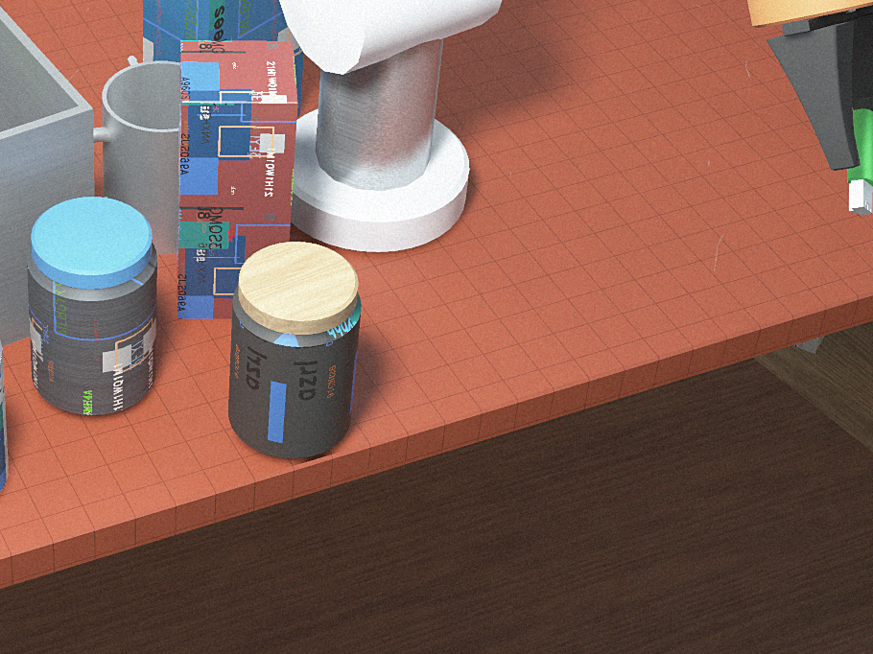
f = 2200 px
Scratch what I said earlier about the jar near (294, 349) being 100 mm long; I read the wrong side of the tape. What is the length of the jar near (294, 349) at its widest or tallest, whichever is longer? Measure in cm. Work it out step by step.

Distance ≈ 135.2 cm
Edge pixels: (290, 458), (299, 242)
Apparent size = √((299 - 290)² + (458 - 242)²) = 216 px
True size = distance × apparent size / focal length = 135.2 × 216 / 2200 = 13.3 cm
